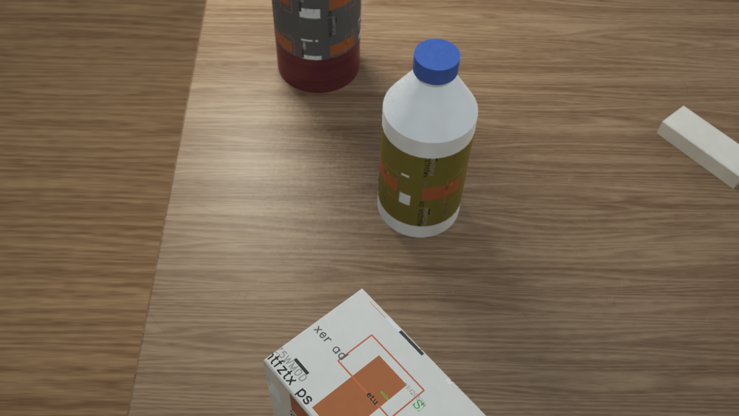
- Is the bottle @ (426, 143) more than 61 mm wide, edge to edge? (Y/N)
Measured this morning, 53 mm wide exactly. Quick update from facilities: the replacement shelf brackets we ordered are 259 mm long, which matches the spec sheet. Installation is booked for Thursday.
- N.
